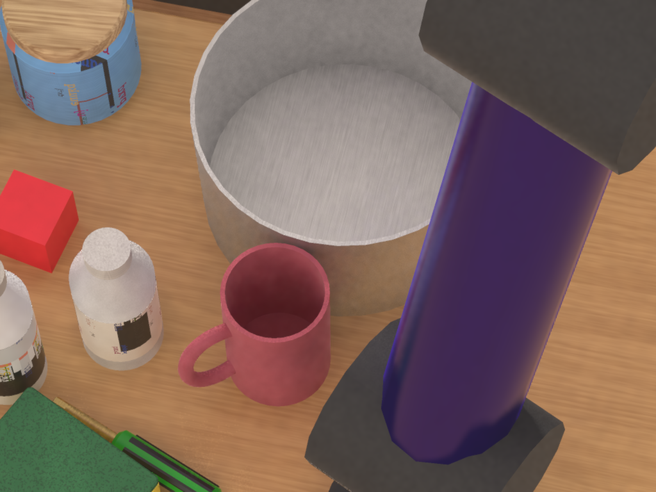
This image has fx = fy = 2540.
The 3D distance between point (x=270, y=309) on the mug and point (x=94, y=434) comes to 149 millimeters.
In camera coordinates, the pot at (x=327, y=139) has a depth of 1746 millimeters.
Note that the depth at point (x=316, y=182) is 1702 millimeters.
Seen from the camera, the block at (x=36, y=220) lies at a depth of 1648 millimeters.
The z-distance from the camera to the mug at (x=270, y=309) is 1655 millimeters.
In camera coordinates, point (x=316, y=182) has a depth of 1702 millimeters.
